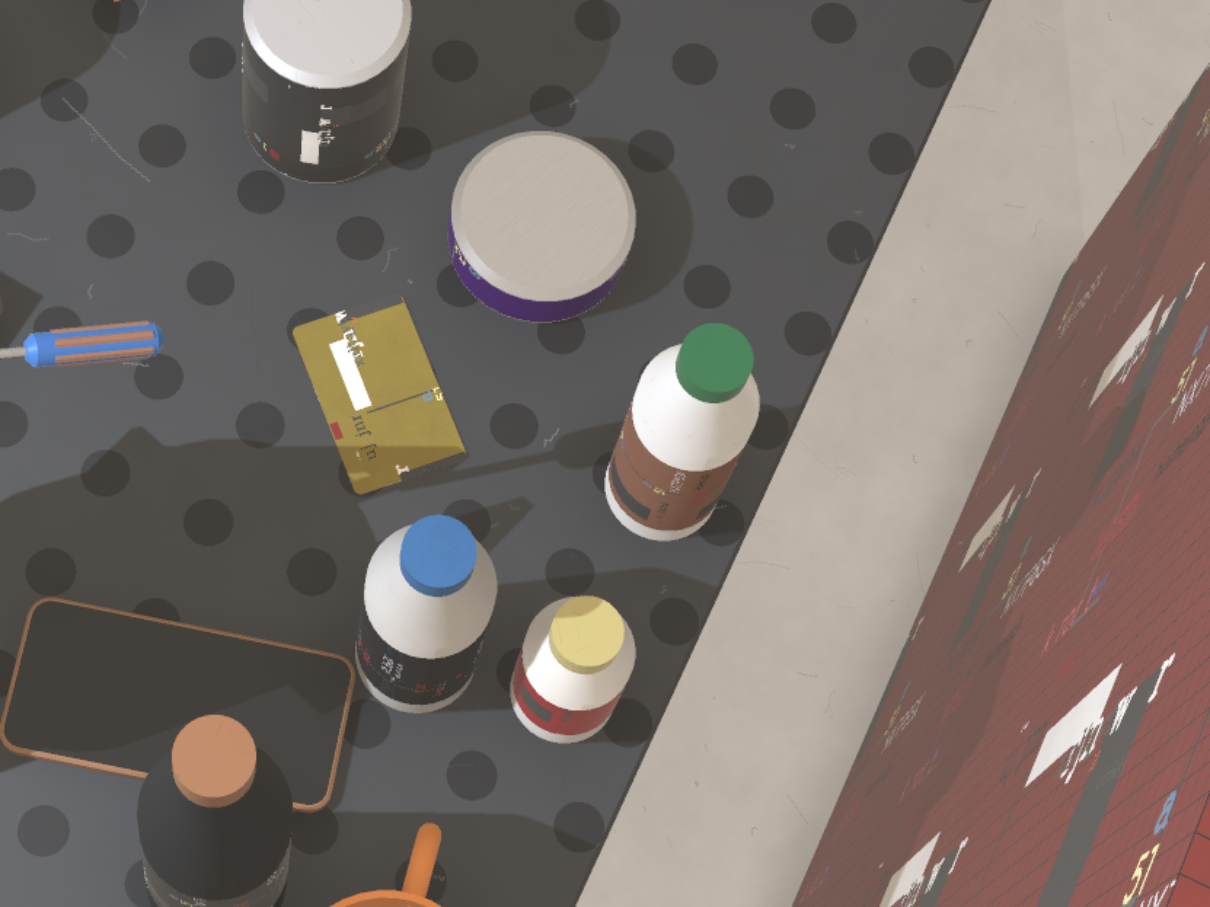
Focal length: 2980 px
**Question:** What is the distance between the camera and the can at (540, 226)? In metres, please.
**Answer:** 1.36 metres.

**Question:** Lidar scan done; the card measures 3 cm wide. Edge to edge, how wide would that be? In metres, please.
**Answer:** 0.03 metres.

